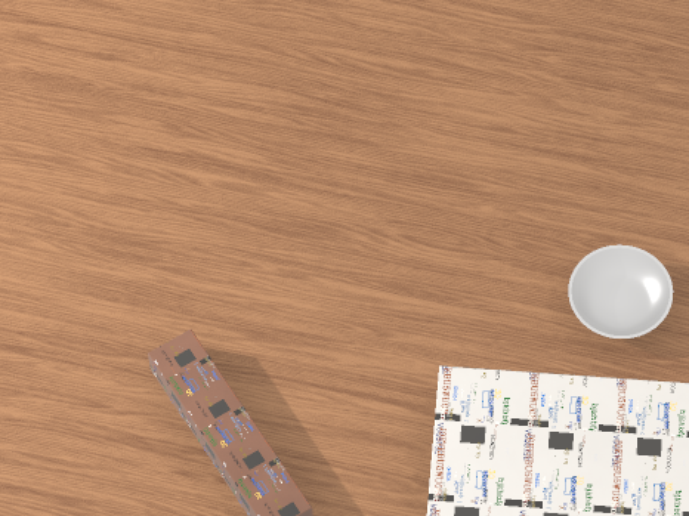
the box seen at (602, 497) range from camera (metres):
3.3
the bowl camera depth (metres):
3.4
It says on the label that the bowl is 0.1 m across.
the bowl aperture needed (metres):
0.1
